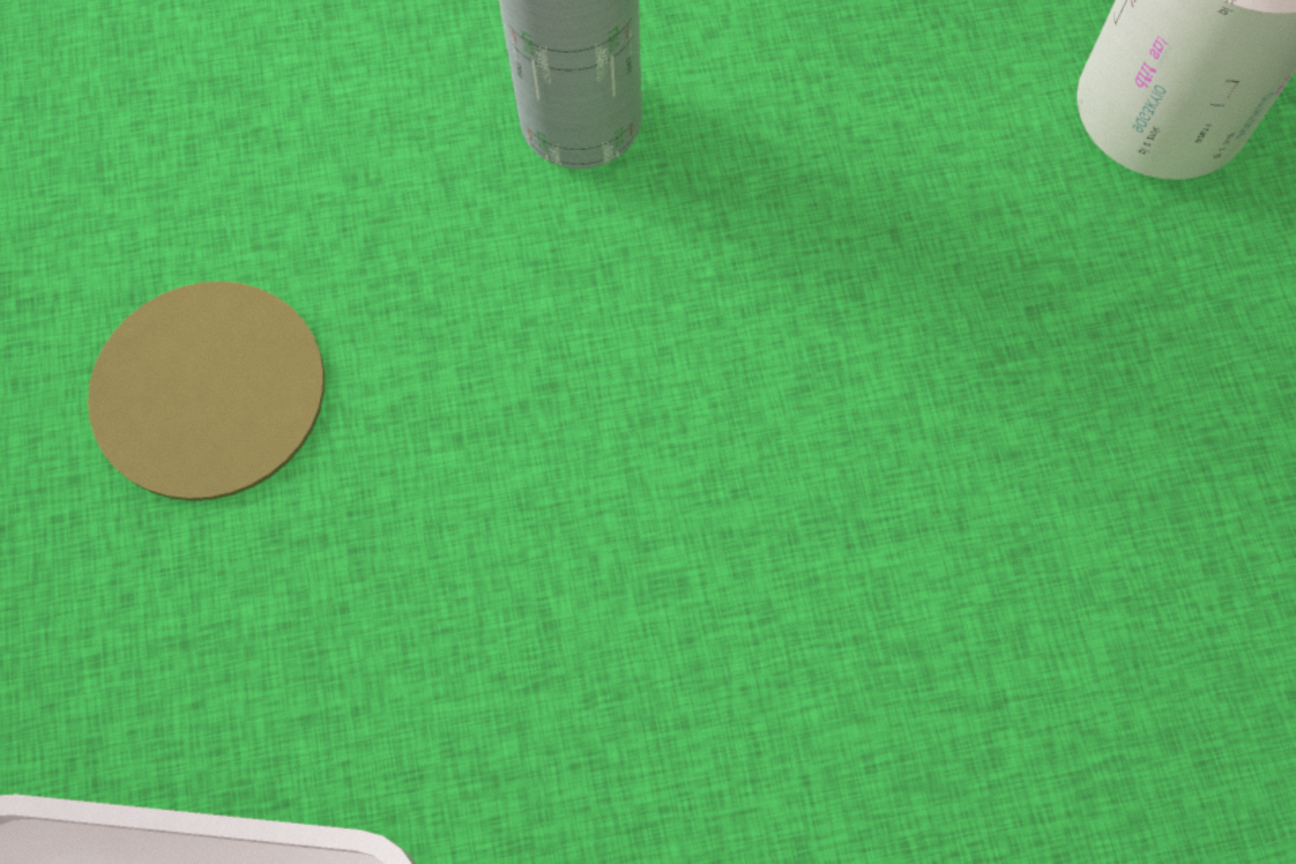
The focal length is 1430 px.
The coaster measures 9.4 centimetres across.
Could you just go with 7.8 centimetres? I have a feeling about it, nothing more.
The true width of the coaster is 9.4 centimetres.
